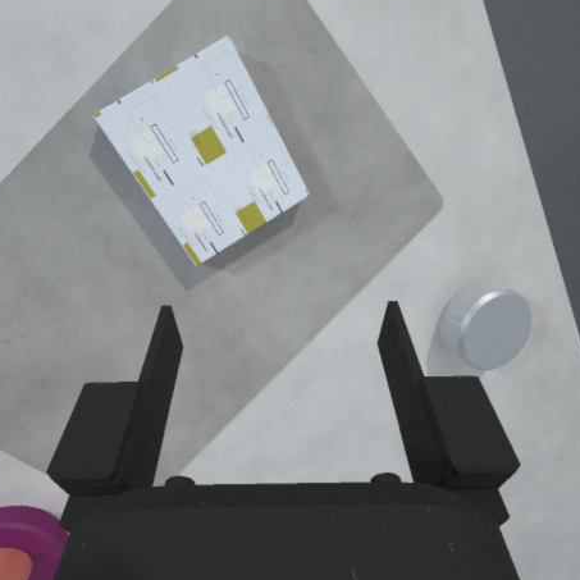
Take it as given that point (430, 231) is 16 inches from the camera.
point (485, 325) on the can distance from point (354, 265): 6.3 inches
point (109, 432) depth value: 3.4 inches
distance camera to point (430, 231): 16 inches
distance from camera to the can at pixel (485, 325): 16.1 inches
